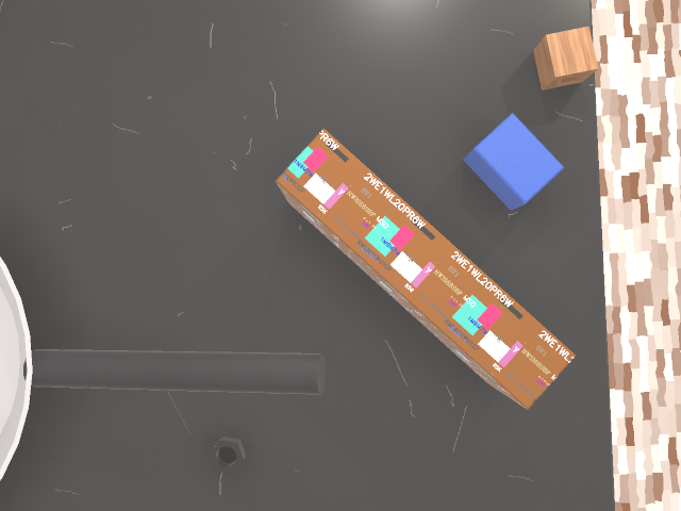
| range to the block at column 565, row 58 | 40 centimeters |
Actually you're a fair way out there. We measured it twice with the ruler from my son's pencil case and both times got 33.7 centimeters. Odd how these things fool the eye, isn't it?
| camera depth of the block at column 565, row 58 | 33.7 centimeters |
